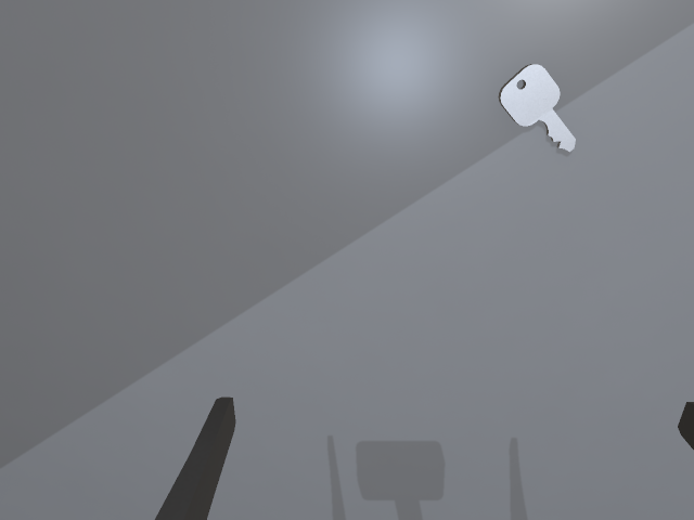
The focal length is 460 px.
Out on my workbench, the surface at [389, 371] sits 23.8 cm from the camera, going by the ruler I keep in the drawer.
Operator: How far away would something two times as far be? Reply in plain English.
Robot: Going by the figure you gave, it's 47.6 cm.
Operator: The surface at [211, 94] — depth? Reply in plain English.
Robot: 18.4 cm.
